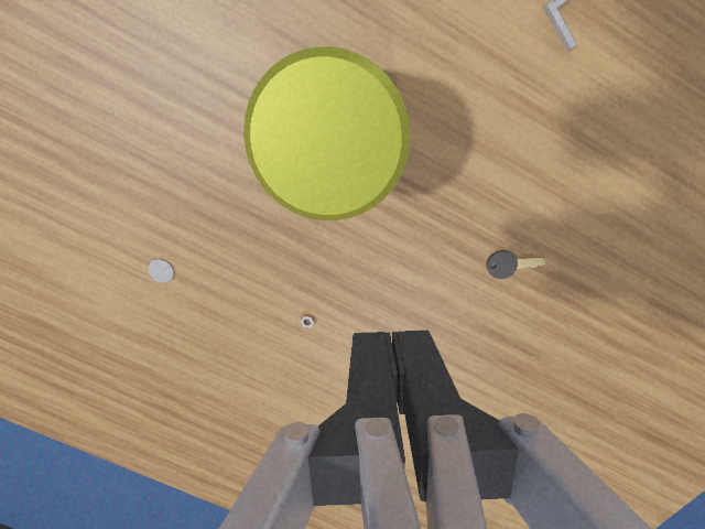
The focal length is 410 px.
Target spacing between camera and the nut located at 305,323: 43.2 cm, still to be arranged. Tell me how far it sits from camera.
34 cm.
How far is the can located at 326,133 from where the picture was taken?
17.8 cm.
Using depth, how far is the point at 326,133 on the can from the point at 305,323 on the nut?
19.4 cm.
